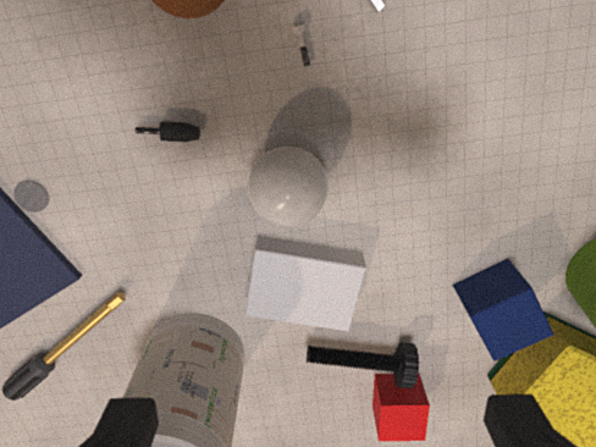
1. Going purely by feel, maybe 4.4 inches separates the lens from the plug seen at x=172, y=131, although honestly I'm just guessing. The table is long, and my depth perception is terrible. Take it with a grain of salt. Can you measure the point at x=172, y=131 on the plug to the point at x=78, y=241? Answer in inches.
3.8 inches.
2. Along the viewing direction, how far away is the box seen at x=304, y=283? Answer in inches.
11.4 inches.
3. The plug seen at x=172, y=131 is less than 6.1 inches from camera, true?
No.
